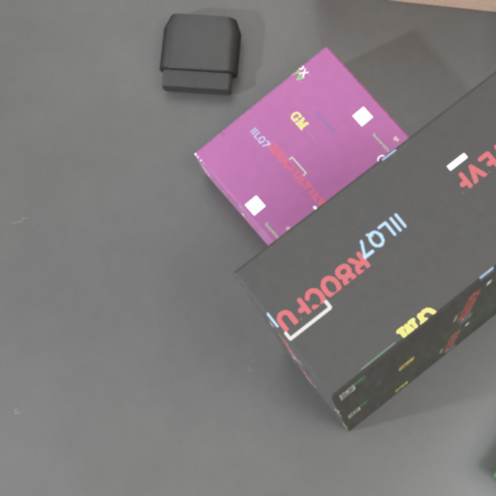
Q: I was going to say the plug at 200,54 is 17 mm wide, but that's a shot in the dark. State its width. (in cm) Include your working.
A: Depth ≈ 50.2 cm
Edges: (161, 51), (239, 56)
Apparent span = √((239 - 161)² + (56 - 51)²) = 78 px
Focal length ≈ 1190 px
Actual span = depth · apparent span / focal length = 50.2 · 78 / 1190 = 3.3 cm
